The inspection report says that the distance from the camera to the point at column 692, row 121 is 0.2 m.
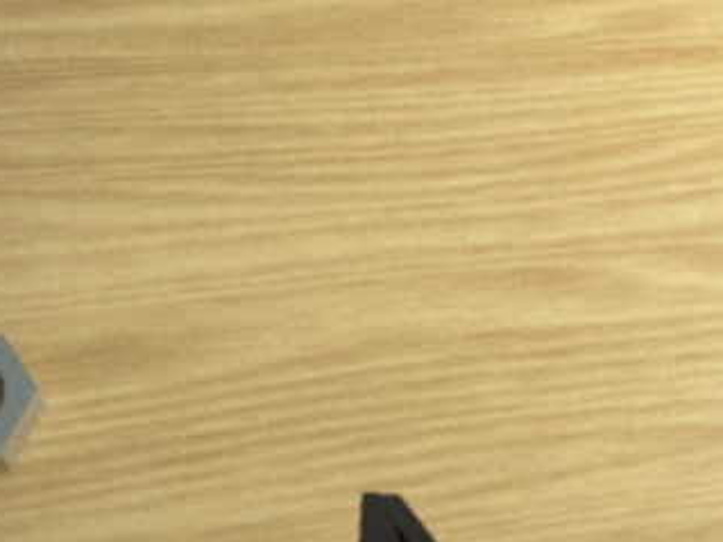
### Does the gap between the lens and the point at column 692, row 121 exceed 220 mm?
Nope.

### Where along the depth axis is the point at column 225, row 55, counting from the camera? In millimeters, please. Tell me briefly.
182 mm.

